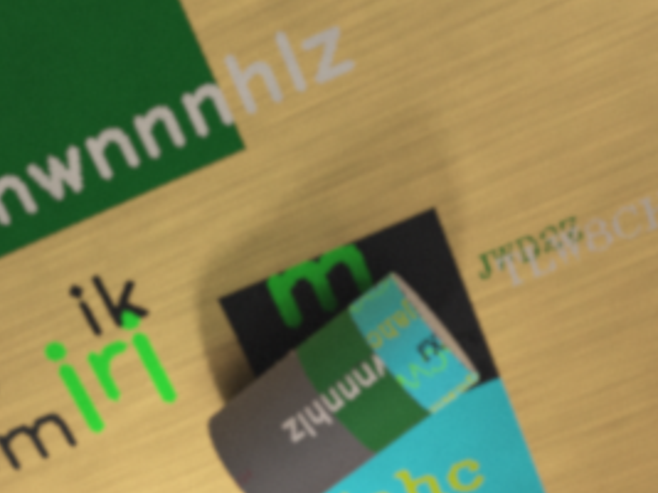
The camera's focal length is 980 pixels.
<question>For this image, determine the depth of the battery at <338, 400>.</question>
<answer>Along the camera's viewing axis, the battery at <338, 400> is 23.5 cm out.</answer>
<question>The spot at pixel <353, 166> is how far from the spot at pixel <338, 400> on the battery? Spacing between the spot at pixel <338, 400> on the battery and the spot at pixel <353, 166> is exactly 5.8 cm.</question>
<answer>In the real scene, the spot at pixel <338, 400> on the battery and the spot at pixel <353, 166> are separated by 5.8 cm, point to point.</answer>
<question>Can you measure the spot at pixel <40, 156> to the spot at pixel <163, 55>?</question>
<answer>The Euclidean distance from the spot at pixel <40, 156> to the spot at pixel <163, 55> measures 3.9 cm.</answer>
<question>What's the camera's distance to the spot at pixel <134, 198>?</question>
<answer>The camera depth at the spot at pixel <134, 198> is 24.2 cm.</answer>
